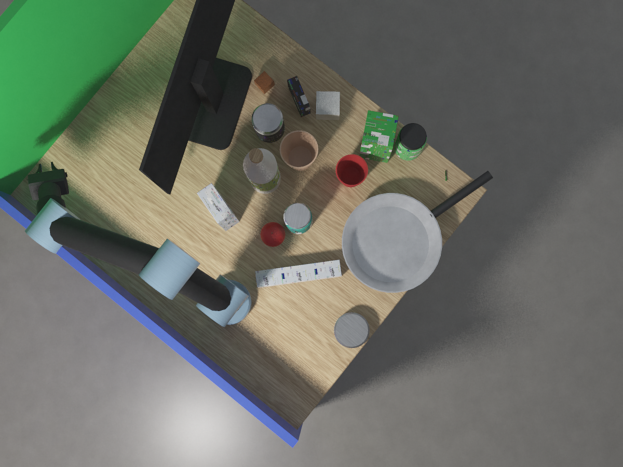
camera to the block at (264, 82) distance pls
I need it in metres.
2.21 m

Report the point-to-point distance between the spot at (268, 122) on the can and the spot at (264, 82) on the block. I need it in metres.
0.14 m

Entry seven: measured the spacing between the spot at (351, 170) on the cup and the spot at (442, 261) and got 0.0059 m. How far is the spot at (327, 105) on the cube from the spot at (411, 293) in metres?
0.89 m

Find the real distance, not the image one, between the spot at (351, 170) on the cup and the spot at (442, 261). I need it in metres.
0.0059 m can't be right. It looks like about 0.76 m.

